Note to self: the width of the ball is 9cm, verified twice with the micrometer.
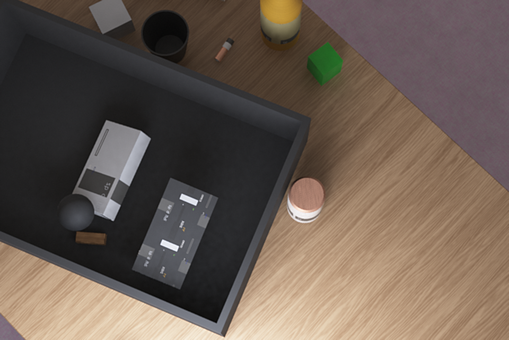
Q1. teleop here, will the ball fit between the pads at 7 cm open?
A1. nope

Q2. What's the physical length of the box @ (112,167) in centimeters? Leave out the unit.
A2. 22

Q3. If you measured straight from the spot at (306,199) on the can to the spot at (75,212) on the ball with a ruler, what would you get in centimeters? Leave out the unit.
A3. 56

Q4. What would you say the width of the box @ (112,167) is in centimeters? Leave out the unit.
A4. 13

